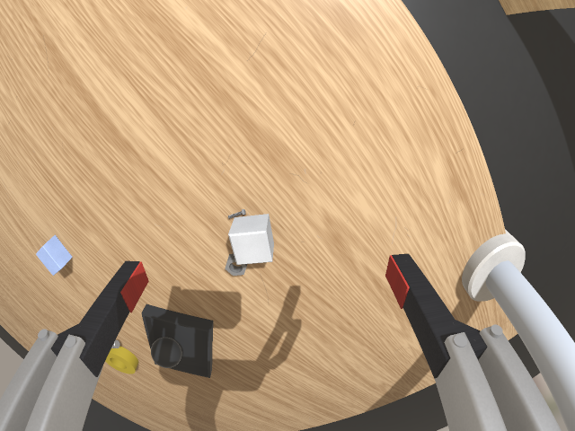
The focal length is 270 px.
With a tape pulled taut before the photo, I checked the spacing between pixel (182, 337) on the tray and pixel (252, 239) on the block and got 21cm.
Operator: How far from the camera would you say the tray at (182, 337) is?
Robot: The depth is 32cm.
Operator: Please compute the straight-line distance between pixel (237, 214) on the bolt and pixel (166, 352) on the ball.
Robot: 21.2cm
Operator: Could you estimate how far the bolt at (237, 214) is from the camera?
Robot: The camera is 23.3cm from the bolt at (237, 214).
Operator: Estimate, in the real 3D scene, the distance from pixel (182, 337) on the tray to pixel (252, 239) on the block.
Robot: It's 21cm.
